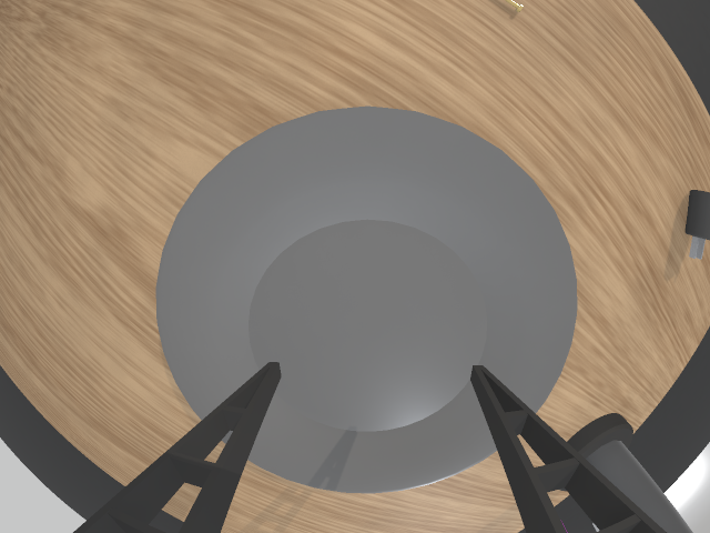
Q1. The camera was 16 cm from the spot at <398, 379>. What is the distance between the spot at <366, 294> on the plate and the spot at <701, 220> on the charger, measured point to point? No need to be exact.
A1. I get 24 cm.

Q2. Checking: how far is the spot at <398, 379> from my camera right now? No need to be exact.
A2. Depth: 16 cm.

